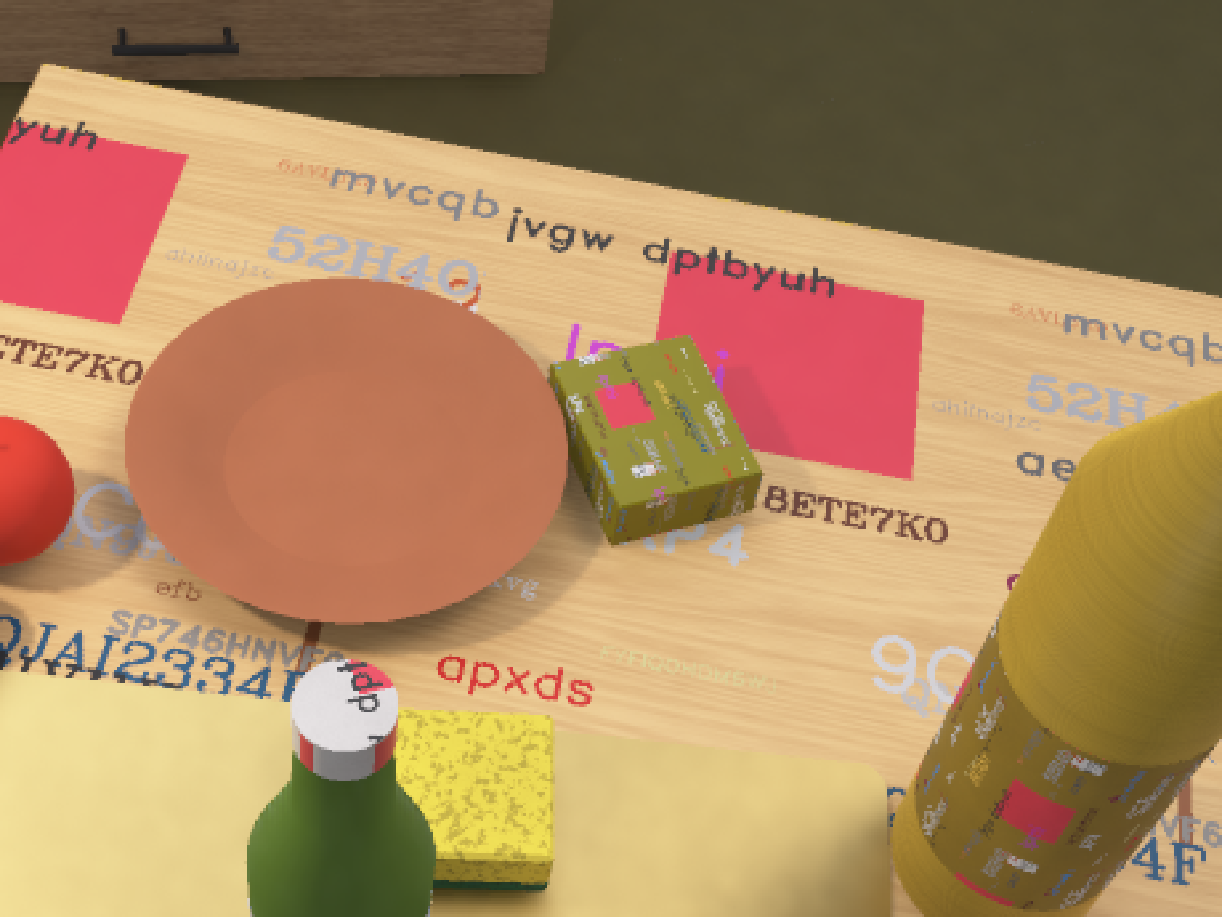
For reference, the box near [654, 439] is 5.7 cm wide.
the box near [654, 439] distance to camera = 65.3 cm.
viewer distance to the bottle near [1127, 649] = 45.4 cm.
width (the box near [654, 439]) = 5.7 cm.
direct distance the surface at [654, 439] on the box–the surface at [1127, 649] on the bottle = 23.5 cm.
